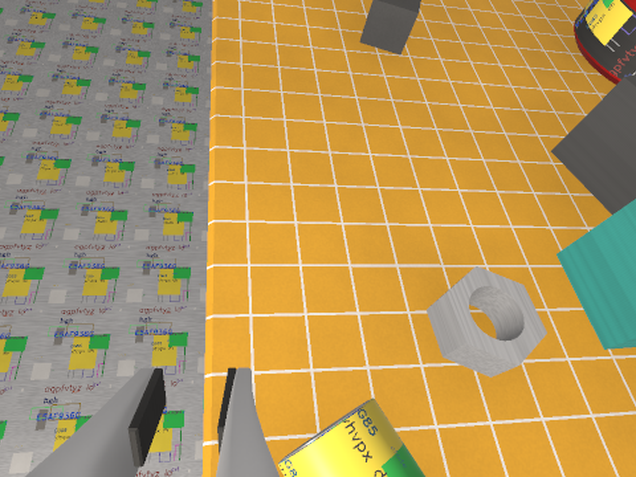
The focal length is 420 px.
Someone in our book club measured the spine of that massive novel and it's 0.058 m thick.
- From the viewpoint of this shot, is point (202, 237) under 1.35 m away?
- yes
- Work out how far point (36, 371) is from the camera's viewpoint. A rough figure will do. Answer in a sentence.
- Point (36, 371) sits about 0.78 m away.
